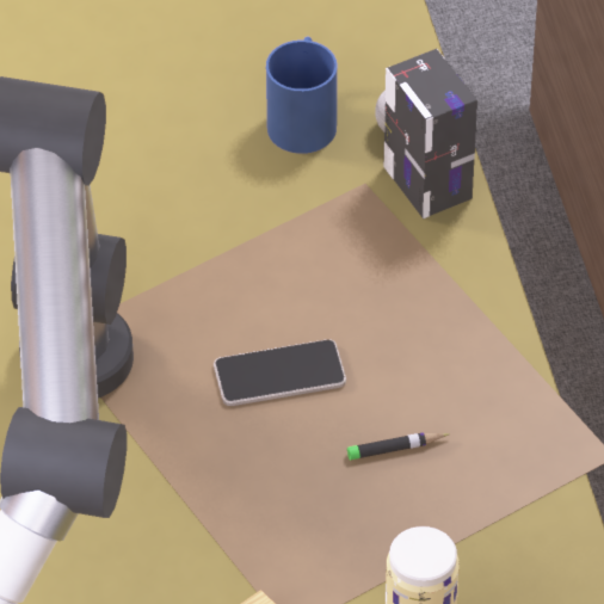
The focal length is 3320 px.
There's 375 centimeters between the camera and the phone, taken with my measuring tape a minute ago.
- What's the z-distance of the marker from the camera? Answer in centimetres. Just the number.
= 368
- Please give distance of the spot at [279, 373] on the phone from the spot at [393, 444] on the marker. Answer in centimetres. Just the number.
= 17
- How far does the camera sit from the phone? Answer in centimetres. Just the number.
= 375
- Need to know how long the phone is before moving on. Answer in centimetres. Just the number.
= 14
